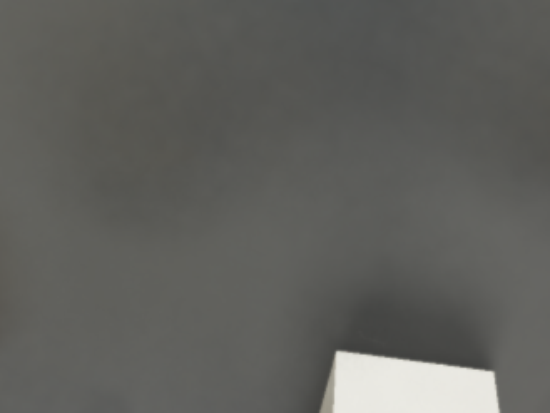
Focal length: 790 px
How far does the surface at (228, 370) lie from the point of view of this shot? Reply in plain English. Close to 6.3in.
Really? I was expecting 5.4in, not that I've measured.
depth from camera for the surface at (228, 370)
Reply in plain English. Depth: 6.3in.
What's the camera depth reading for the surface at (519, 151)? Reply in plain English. Around 4.6in.
